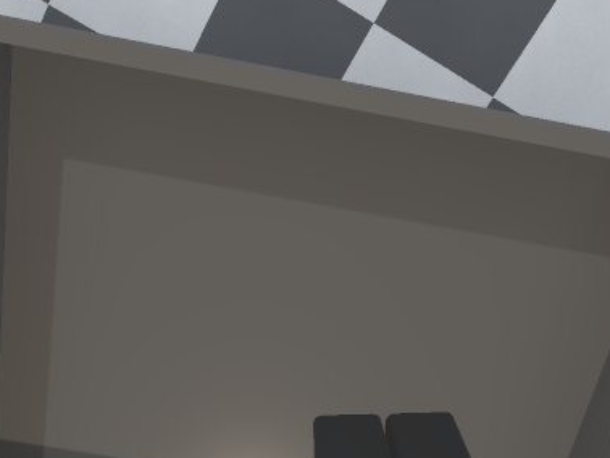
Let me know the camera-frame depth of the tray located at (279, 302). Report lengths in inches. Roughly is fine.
Around 8 inches.
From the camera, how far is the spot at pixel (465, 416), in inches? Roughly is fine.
Around 9 inches.
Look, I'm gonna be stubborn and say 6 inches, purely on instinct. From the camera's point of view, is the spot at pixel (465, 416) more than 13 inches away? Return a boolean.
False
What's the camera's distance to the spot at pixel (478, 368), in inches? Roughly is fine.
Around 9 inches.
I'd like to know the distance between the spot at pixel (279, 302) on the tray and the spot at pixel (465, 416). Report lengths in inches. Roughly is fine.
Around 3 inches.
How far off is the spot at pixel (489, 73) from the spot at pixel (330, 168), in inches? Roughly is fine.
Around 2 inches.
